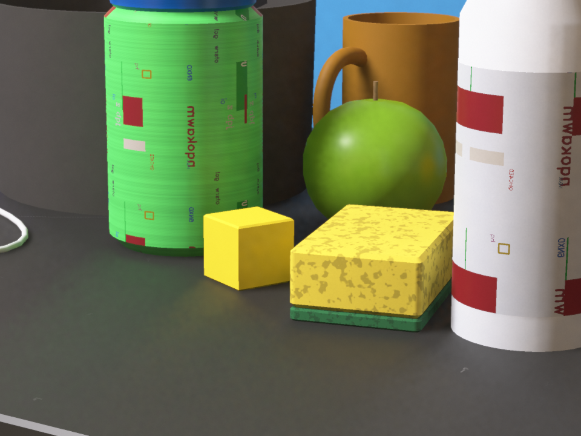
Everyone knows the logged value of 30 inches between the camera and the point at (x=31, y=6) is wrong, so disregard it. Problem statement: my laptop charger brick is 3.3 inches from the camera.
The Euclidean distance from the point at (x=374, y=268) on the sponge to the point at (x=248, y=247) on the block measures 3.2 inches.
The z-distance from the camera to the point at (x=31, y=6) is 38.8 inches.
